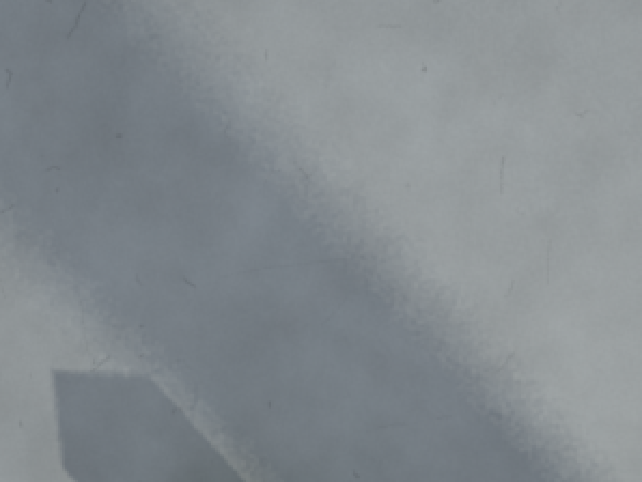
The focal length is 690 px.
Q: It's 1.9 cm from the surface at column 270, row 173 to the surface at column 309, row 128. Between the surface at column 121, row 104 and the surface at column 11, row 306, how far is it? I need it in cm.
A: 8.5 cm
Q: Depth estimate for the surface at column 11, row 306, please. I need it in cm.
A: 25.8 cm
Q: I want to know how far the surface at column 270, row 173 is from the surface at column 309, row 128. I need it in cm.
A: 1.9 cm
